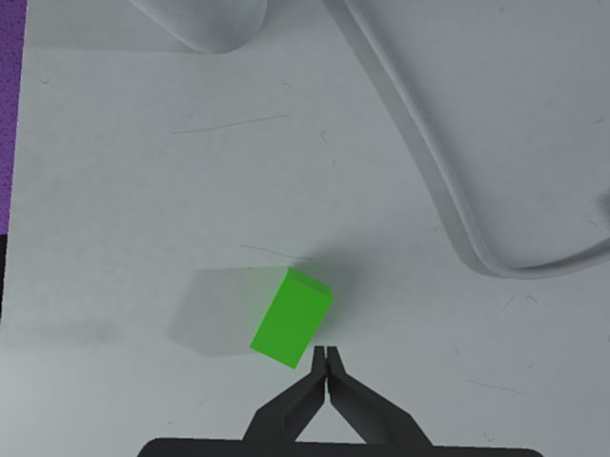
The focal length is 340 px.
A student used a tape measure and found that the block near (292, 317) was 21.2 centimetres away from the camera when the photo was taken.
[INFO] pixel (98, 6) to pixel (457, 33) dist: 23.2 centimetres.
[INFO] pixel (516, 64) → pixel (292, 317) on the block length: 21.7 centimetres.
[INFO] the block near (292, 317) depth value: 21.2 centimetres.
